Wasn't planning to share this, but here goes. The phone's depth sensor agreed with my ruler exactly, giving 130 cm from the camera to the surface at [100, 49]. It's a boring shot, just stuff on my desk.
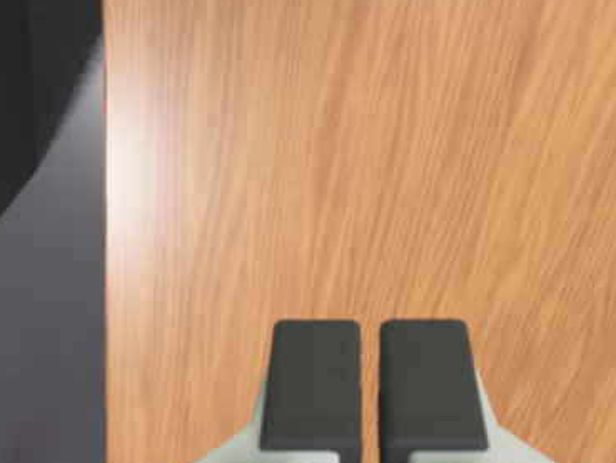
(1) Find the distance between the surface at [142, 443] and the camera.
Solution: 58.2 cm
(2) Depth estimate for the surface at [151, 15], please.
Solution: 41.1 cm
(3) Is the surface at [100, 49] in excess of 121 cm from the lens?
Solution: yes
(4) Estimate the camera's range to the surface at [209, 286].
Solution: 50.2 cm
